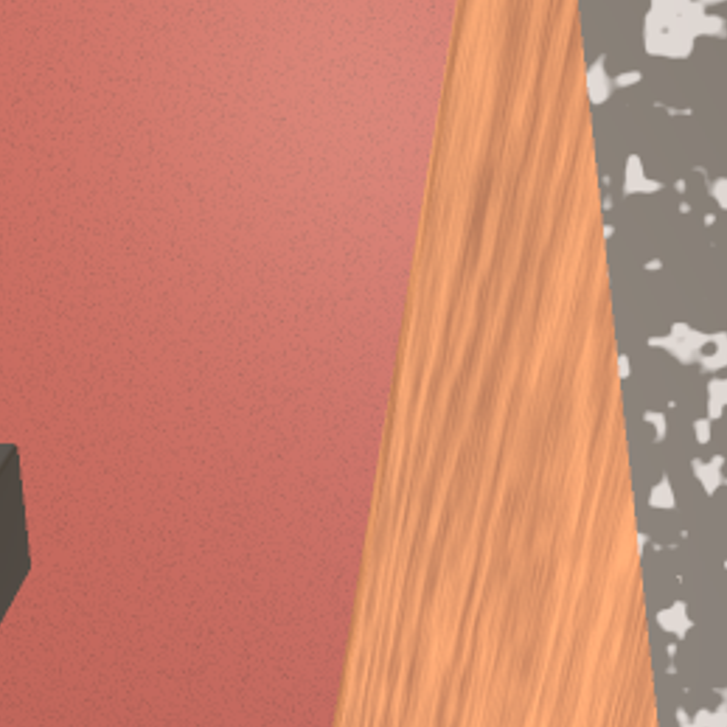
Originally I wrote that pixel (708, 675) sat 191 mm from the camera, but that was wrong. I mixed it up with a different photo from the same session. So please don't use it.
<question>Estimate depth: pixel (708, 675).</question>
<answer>The distance between the lens and pixel (708, 675) is 343 mm.</answer>
